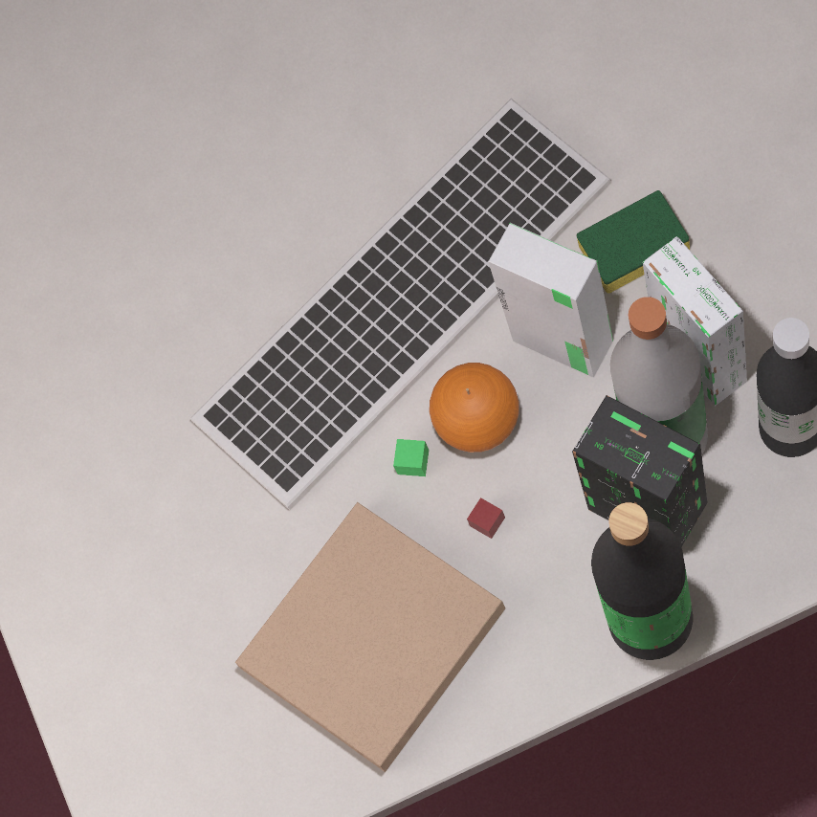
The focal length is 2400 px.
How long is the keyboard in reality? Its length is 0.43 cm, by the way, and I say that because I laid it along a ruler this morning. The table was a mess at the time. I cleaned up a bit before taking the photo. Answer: 0.43 cm can't be right. It looks like about 0.43 m.
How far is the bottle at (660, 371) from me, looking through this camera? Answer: 1.98 m
